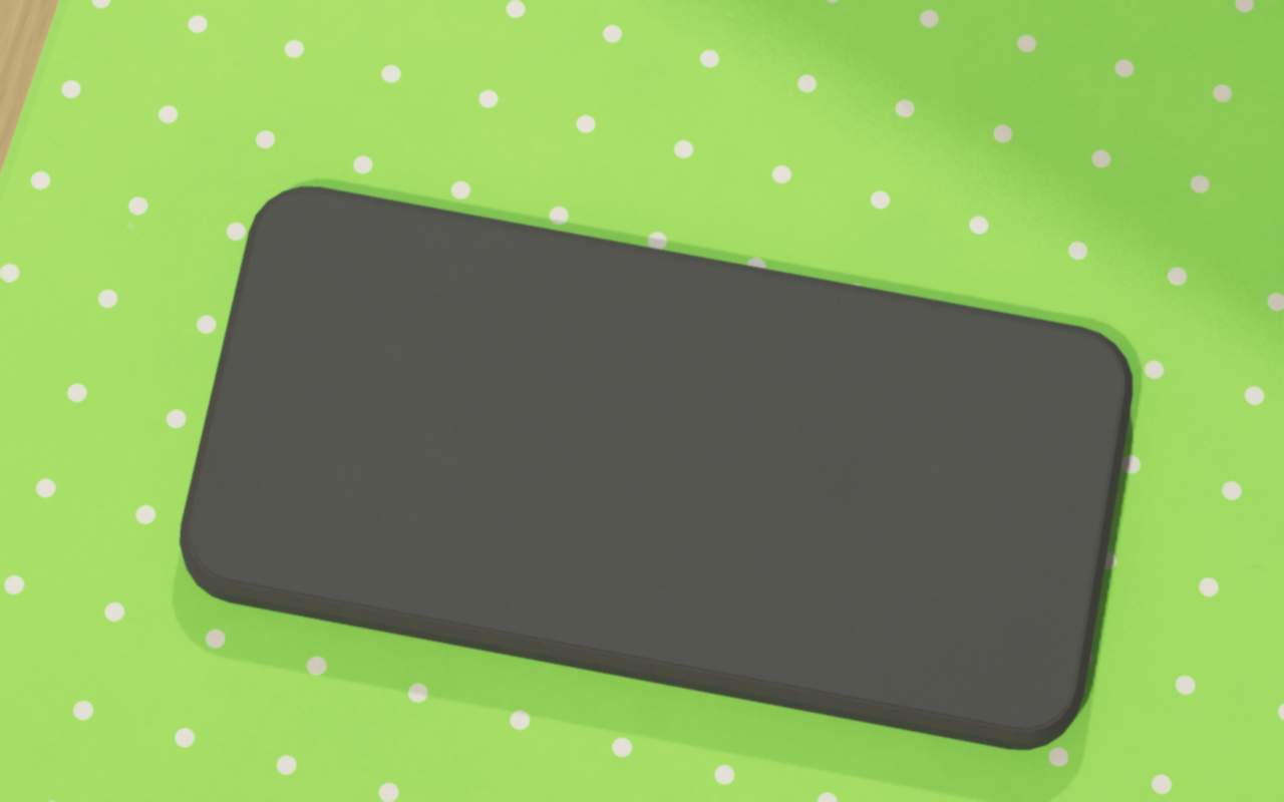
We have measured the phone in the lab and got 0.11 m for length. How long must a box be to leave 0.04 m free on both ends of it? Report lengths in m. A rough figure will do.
0.19 m

